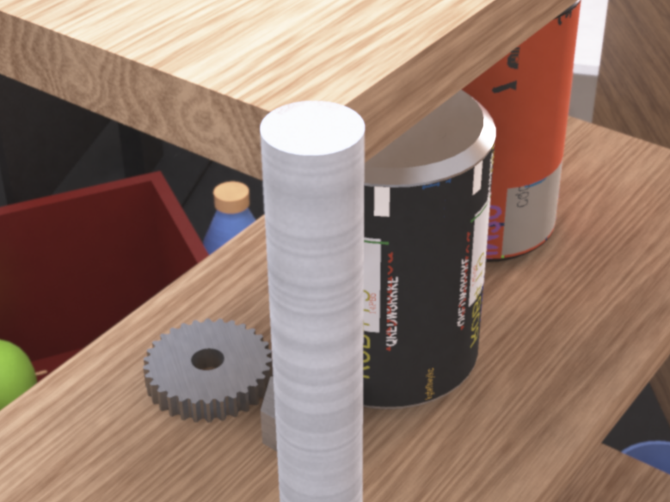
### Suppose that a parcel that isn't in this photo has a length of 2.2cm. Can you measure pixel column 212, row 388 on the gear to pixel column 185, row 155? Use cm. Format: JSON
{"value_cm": 99.6}

